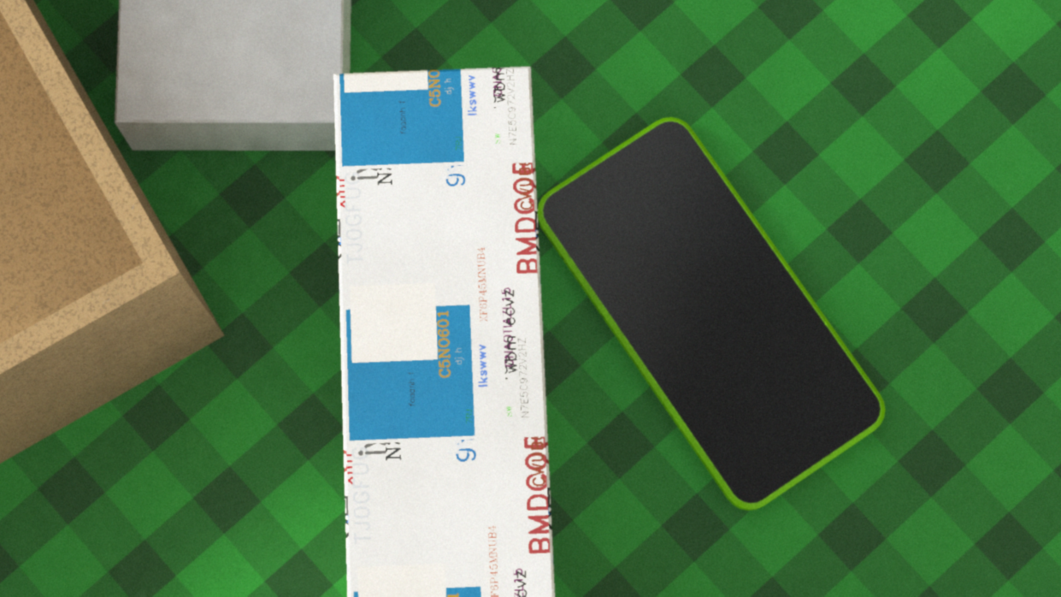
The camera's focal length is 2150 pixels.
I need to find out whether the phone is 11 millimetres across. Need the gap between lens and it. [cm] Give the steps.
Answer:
True size ≈ 6.9 cm
Edges: (634, 364), (784, 260)
Size in pixels = √((784 − 634)² + (364 − 260)²) = 183 px
Distance = focal length × true size ÷ size in pixels = 2150 × 6.9 ÷ 183 = 81.1 cm
